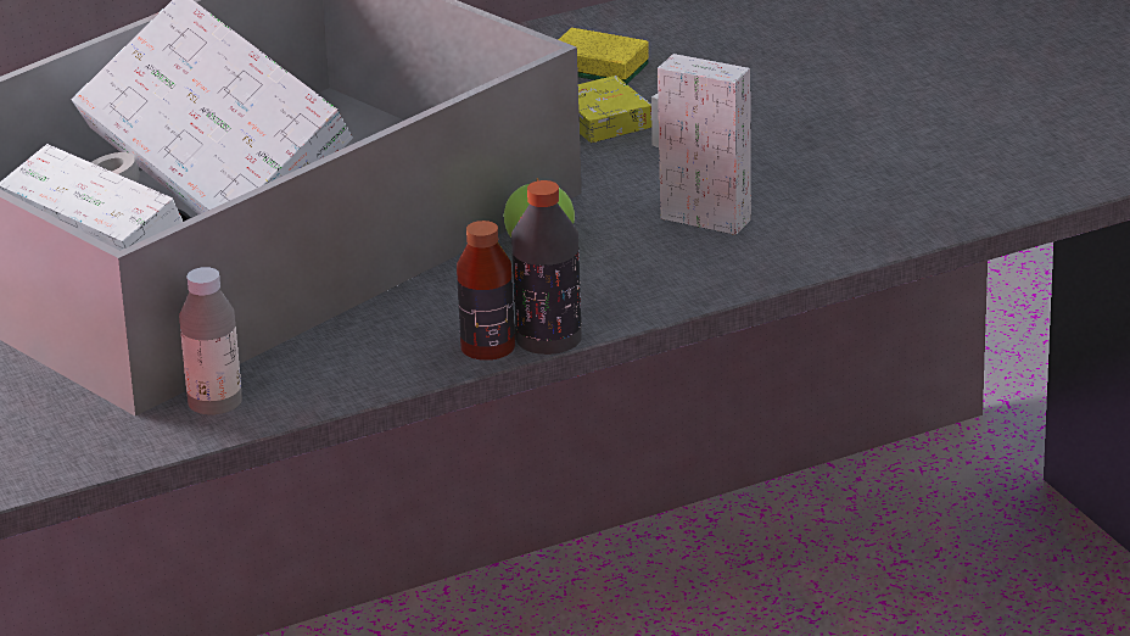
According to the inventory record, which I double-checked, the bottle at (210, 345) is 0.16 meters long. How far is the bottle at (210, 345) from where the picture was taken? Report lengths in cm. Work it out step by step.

True span ≈ 16.0 cm (your figure)
Edges: (202, 268), (215, 413)
Apparent span = √((215 − 202)² + (413 − 268)²) = 146 px
Focal length ≈ 3220 px
Depth = focal length × true span / apparent span = 3220 × 16.0 / 146 = 352.9 cm
